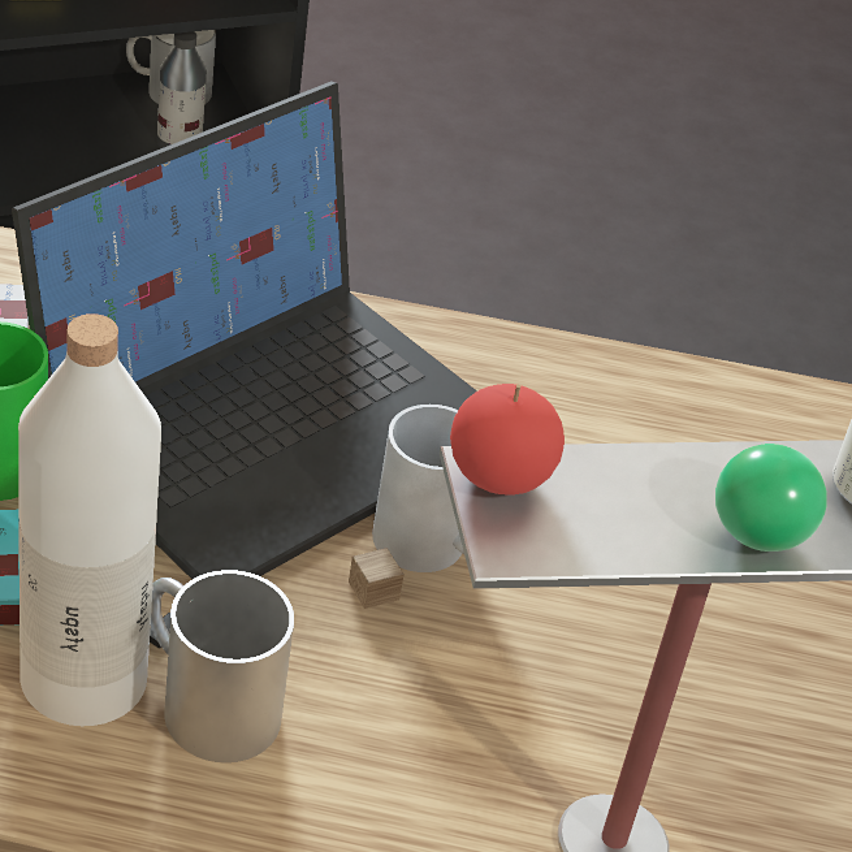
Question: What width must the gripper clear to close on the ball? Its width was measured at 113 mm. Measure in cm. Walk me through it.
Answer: Actual size = 11.3 cm (as stated)
No estimate is needed, so the answer is 11.3 cm.
